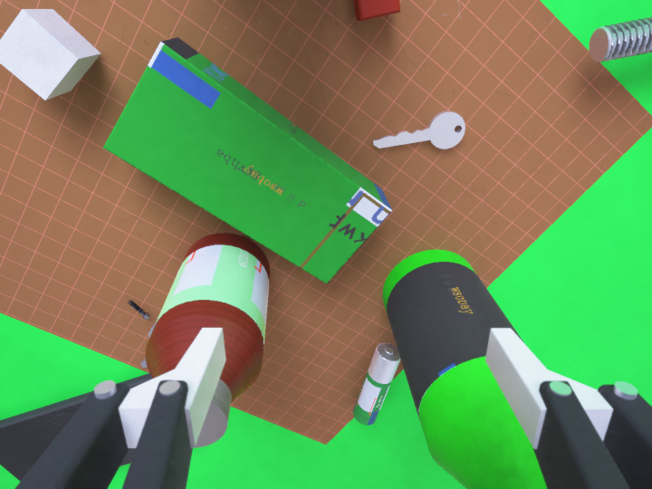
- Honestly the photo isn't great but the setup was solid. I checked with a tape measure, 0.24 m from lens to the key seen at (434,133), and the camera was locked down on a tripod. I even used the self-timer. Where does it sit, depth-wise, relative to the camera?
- 0.24 m
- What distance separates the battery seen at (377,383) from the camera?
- ~0.311 m
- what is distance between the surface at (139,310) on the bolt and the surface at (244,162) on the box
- ~0.139 m
